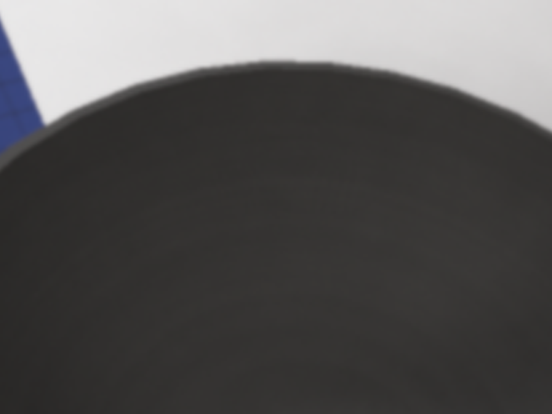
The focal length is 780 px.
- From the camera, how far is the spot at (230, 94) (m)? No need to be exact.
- I'd say 0.2 metres.
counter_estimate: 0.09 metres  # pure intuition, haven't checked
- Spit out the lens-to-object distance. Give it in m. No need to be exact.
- It's 0.2 metres away.
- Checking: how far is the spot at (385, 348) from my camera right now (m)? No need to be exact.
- I'd say 0.22 metres.
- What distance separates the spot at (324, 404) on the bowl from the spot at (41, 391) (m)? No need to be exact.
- roughly 0.07 metres
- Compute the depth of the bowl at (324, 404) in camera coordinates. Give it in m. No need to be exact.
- Roughly 0.21 metres from the viewpoint.
